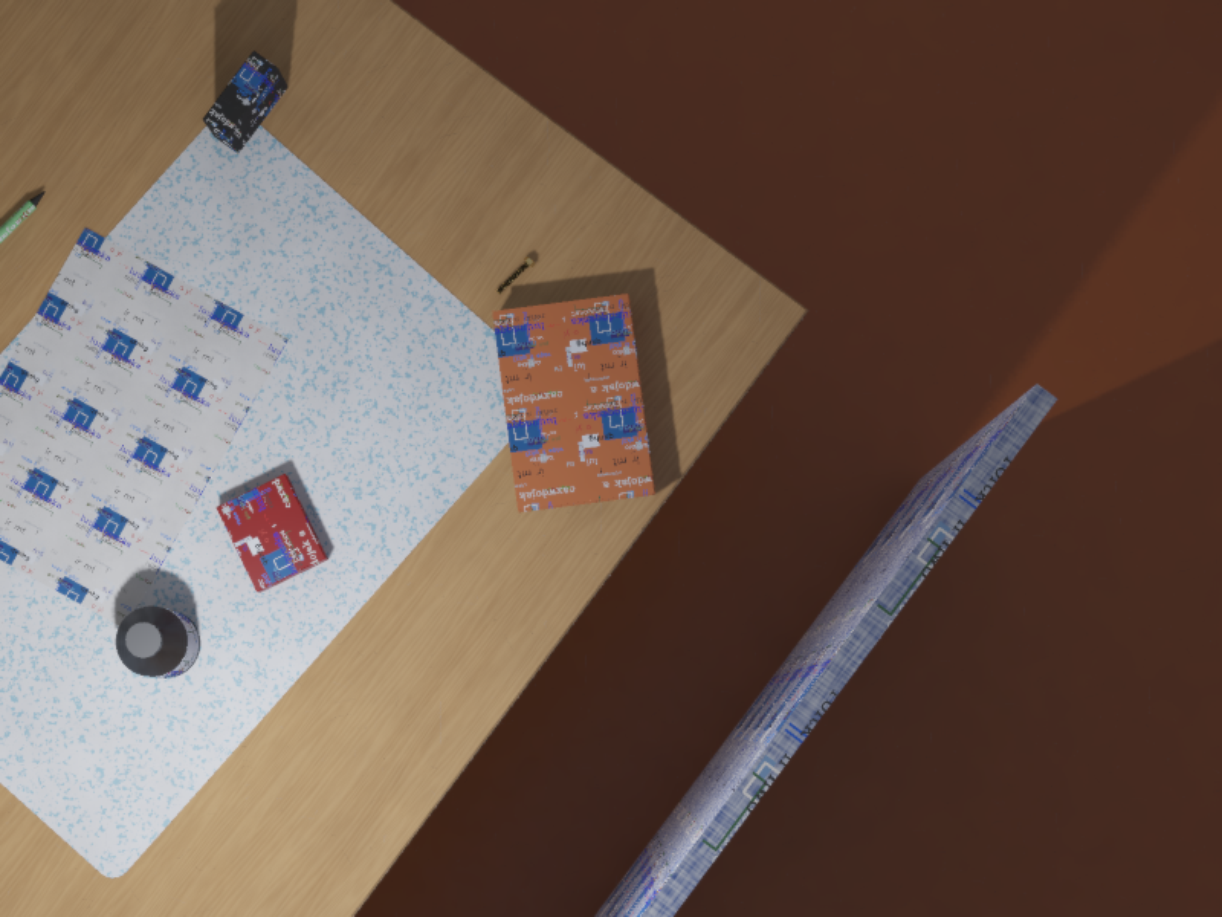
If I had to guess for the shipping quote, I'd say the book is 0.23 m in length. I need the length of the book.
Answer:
~0.18 m
